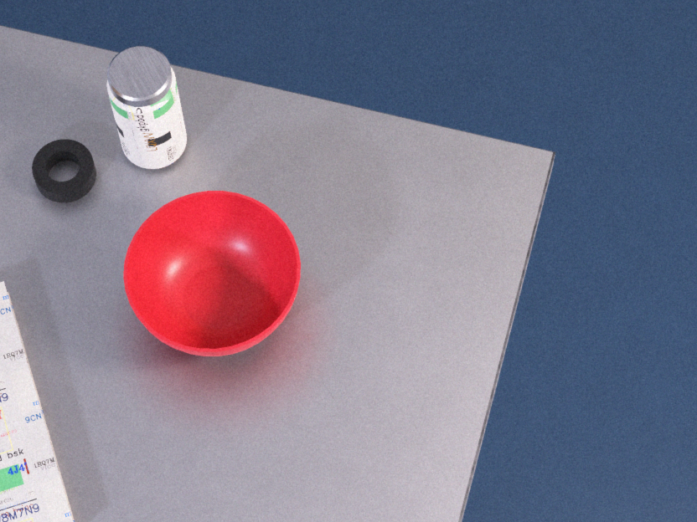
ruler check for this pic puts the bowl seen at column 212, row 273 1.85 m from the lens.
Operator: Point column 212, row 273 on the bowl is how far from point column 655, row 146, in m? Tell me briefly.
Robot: Straight line: 1.23 m.
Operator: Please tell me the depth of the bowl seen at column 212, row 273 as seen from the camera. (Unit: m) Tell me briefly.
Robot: No need to estimate: it's 1.85 m.
